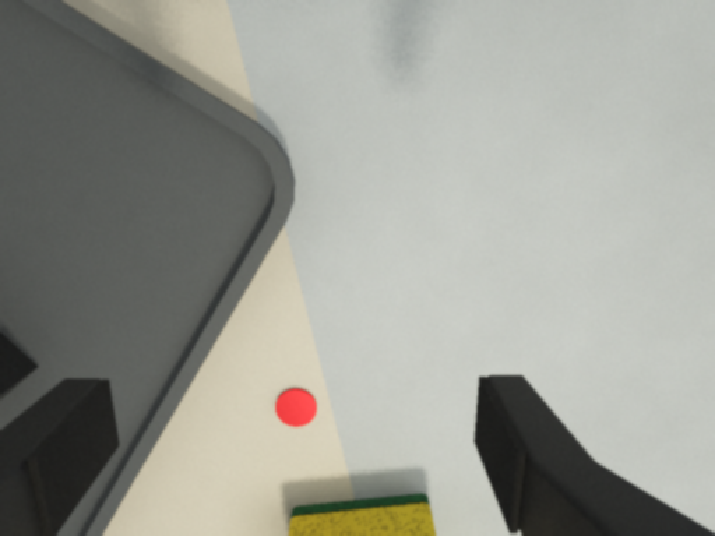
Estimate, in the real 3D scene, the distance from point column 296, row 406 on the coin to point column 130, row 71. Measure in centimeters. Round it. Around 16 cm
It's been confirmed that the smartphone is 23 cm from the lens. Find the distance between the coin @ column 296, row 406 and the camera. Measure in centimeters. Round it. Around 23 cm
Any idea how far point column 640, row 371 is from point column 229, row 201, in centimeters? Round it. Around 20 cm
